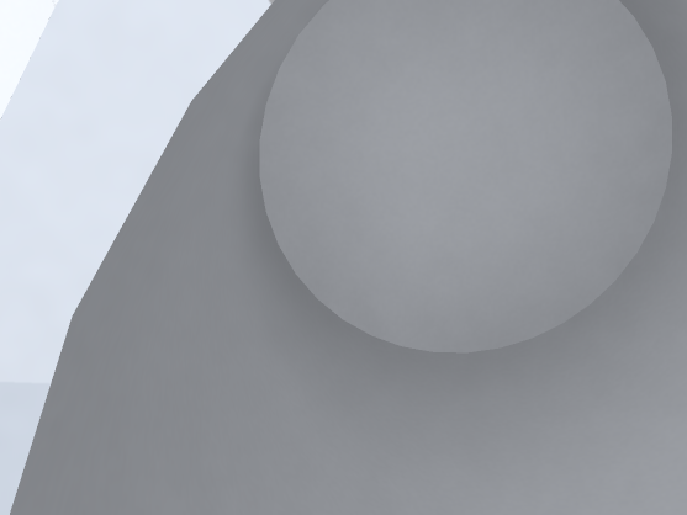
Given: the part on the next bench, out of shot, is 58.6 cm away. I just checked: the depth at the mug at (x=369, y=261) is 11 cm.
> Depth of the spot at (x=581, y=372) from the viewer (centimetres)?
10.1 cm
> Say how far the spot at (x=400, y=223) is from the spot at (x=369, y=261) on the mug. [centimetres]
0.8 cm
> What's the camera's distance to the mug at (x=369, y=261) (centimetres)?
11 cm
